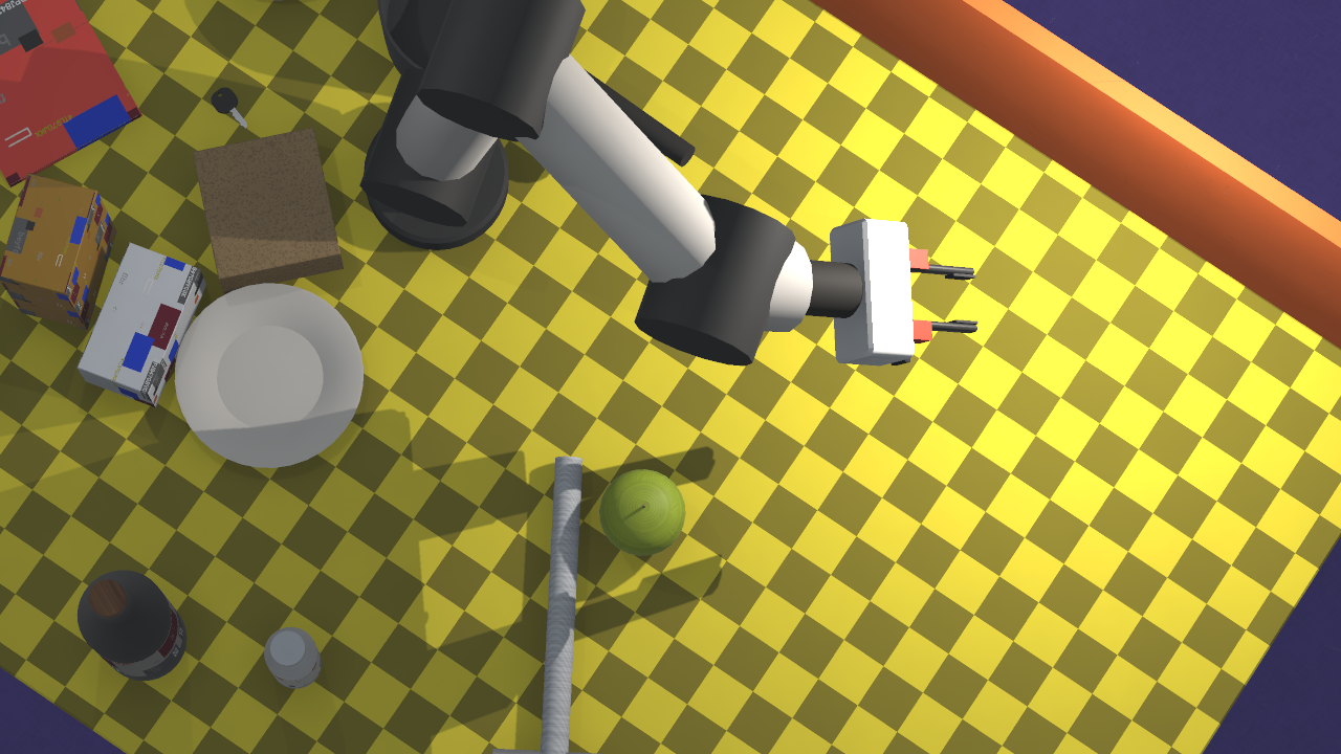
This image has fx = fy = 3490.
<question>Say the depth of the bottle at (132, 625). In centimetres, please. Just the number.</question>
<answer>292</answer>
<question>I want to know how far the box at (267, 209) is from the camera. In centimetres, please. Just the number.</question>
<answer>316</answer>
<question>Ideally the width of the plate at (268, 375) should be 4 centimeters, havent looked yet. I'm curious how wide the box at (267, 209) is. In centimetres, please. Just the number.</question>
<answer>11</answer>
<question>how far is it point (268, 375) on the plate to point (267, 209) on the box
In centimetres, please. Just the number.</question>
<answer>15</answer>
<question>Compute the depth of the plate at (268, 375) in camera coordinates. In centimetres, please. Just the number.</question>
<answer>319</answer>
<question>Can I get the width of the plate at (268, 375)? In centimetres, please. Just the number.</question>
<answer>17</answer>
